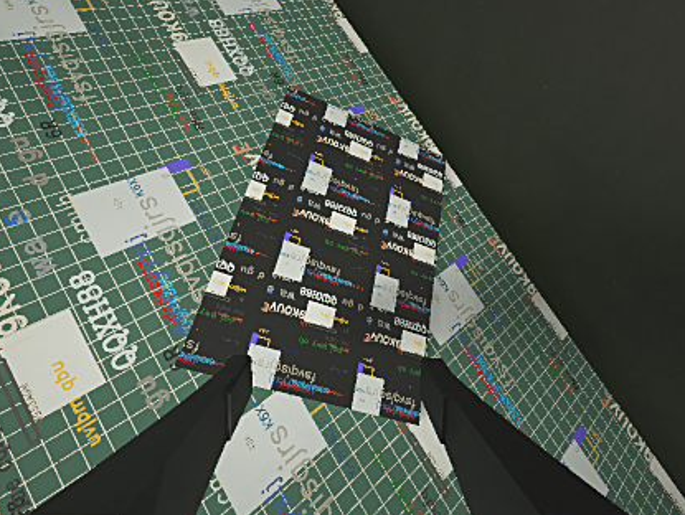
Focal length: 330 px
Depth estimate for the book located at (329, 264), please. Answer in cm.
About 24.8 cm.
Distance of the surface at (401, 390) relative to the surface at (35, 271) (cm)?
About 24.1 cm.
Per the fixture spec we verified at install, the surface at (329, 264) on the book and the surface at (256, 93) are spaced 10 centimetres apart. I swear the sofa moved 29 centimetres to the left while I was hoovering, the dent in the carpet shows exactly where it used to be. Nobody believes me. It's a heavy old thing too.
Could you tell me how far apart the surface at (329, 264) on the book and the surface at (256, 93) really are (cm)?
10 cm.
